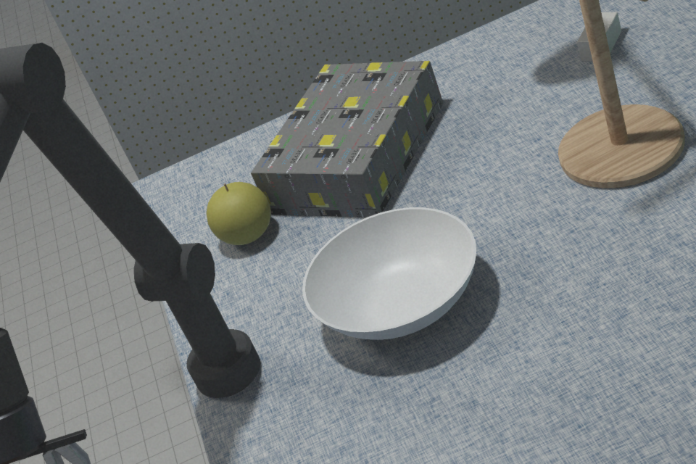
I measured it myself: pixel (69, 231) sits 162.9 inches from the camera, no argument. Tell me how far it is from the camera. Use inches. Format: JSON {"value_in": 162.9}
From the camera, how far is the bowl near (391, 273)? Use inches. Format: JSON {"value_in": 63.4}
